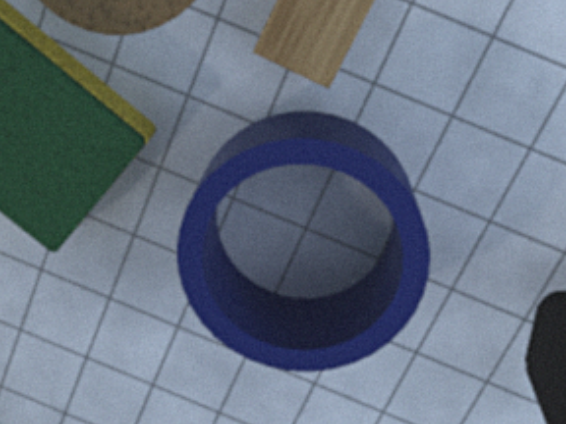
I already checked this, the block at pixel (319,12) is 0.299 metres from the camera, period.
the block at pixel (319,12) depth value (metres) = 0.299
